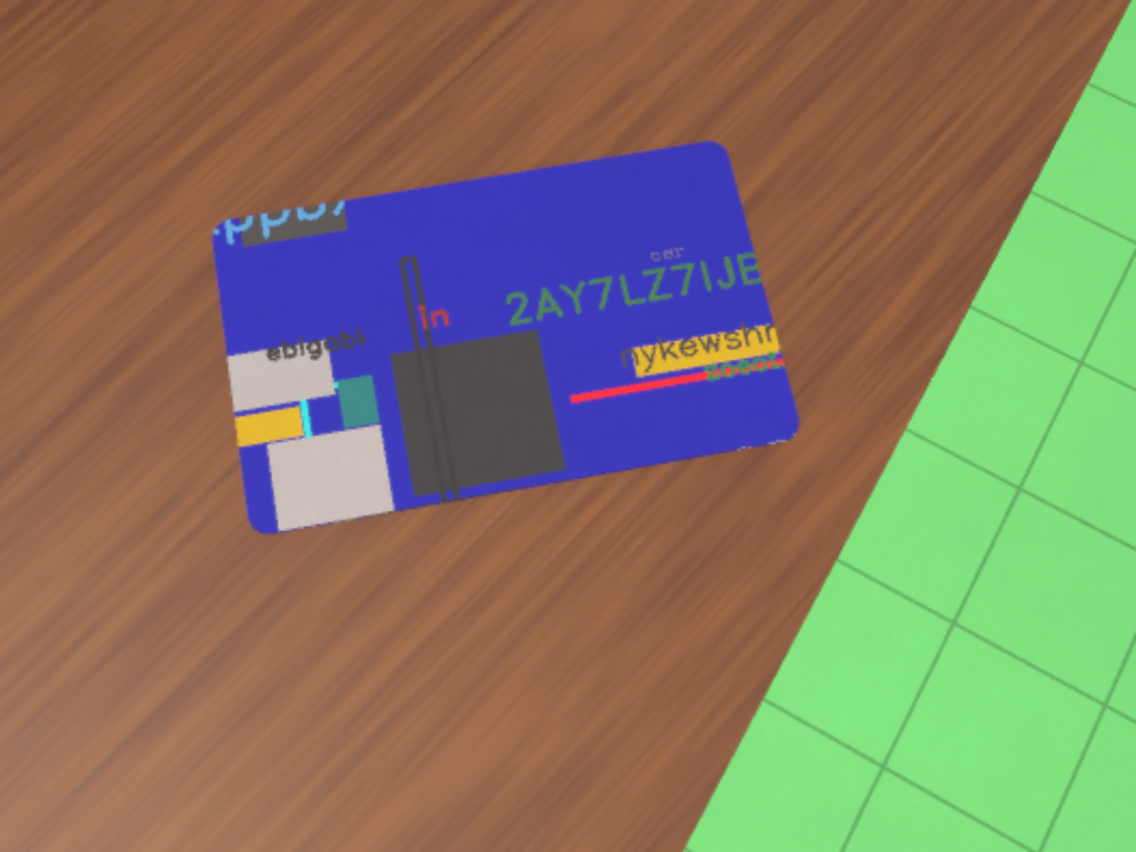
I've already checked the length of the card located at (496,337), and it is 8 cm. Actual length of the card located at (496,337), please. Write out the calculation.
True span ≈ 8.0 cm (from the question)
Answer: 8.0 cm
